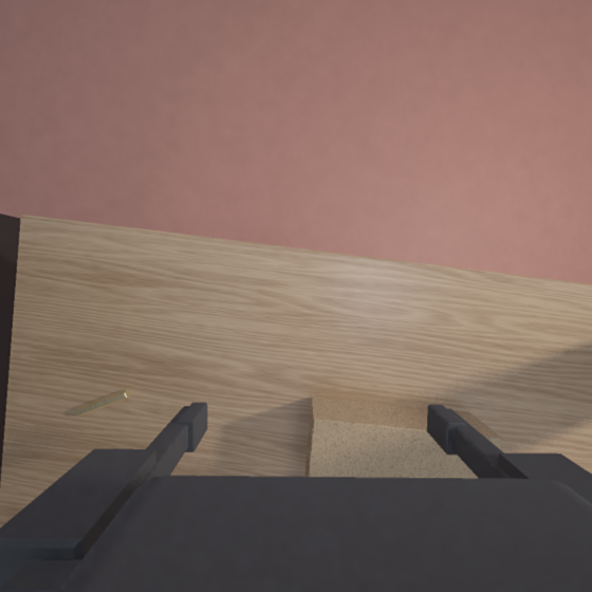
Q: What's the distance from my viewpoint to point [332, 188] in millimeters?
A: Approximately 1027 mm.
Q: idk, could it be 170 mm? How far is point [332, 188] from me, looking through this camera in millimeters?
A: Approximately 1027 mm.
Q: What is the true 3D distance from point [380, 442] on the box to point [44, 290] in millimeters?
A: Approximately 333 mm.
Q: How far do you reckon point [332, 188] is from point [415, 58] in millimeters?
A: Approximately 563 mm.
